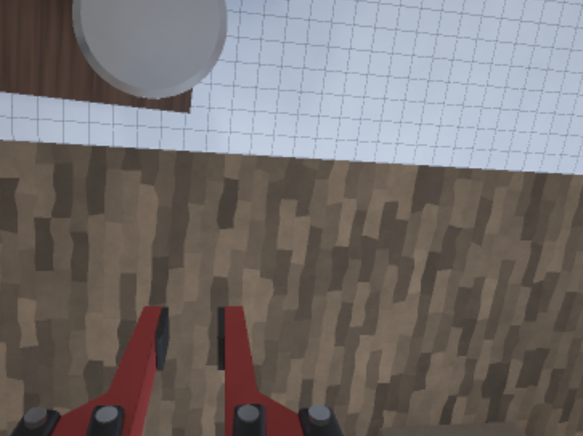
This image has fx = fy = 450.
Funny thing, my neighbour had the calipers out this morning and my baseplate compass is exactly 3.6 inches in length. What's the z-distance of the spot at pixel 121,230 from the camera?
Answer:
36.2 inches
